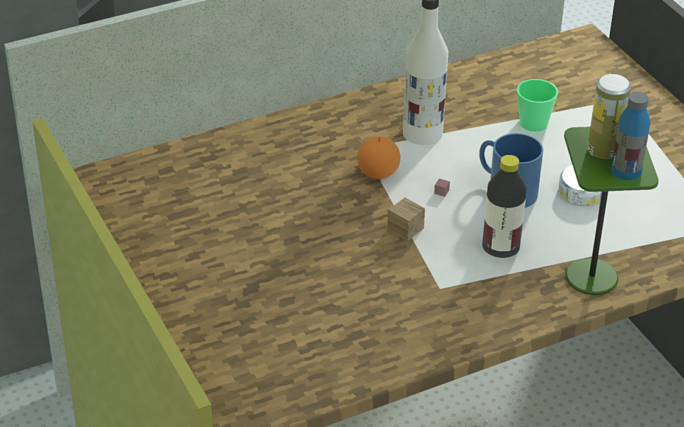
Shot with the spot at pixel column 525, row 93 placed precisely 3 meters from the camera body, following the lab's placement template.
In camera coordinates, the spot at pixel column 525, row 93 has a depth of 3 meters.
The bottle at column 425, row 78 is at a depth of 2.86 meters.
